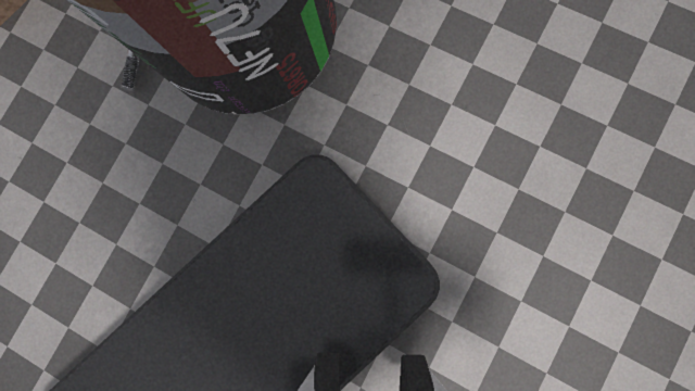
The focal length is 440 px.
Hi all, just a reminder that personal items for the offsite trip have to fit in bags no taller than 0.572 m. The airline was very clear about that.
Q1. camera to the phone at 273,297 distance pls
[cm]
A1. 16

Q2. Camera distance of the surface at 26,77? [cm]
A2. 18.9

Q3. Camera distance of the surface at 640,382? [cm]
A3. 15.4

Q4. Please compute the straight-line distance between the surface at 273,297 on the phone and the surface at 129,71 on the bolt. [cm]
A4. 10.8

